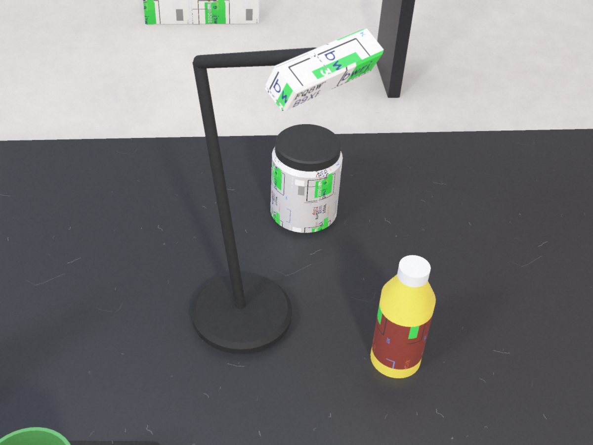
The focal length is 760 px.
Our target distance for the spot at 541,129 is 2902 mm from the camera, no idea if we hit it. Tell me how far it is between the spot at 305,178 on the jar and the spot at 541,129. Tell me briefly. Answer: My estimate is 1543 mm.
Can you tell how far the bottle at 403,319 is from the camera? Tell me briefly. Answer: Around 739 mm.
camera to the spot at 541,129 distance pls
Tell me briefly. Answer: Its depth is about 2244 mm.
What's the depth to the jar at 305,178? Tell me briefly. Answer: That's 892 mm.
